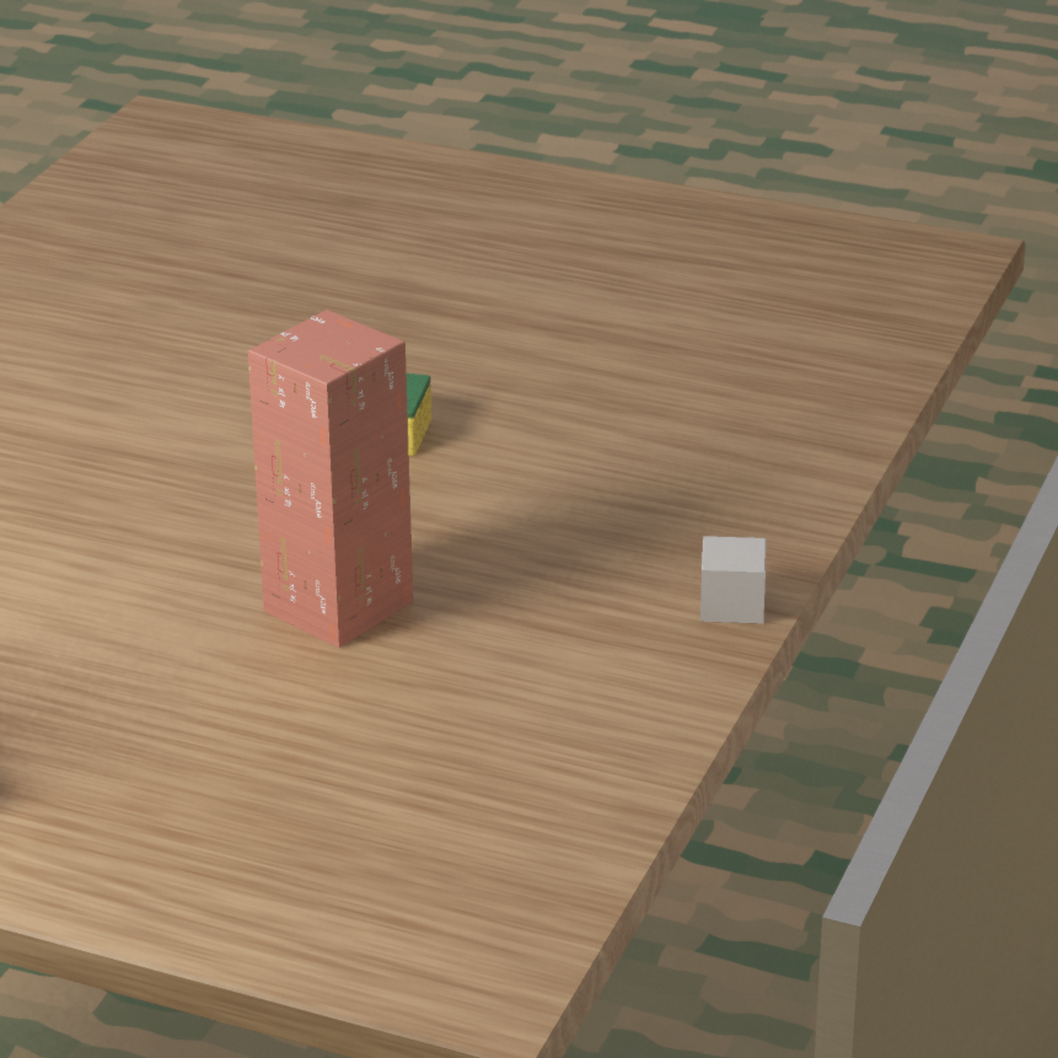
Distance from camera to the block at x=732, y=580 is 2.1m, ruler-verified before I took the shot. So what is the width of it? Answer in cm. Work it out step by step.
Distance ≈ 210.0 cm (as stated)
Edges: (702, 579), (765, 581)
Apparent size = √((765 − 702)² + (581 − 579)²) = 63 px
Focal length ≈ 3120 px
Real size = distance × apparent size / focal length = 210.0 × 63 / 3120 = 4.2 cm
